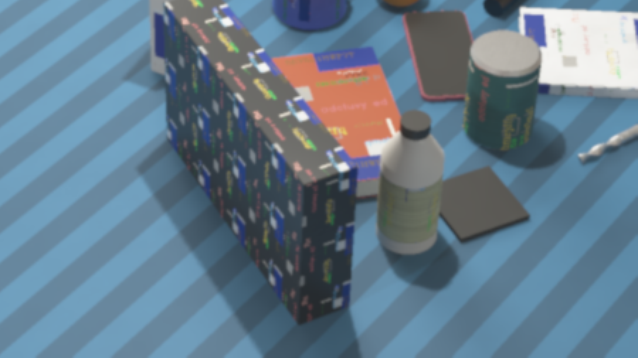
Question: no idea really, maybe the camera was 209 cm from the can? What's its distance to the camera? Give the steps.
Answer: Physical size ~ 12.6 cm
Edge pixels: (493, 149), (509, 31)
Apparent size = sqrt((509 - 493)**2 + (149 - 31)**2) = 119 px
Focal length ~ 1900 px
Depth = focal length * physical size / apparent size = 1900 * 12.6 / 119 = 201.2 cm
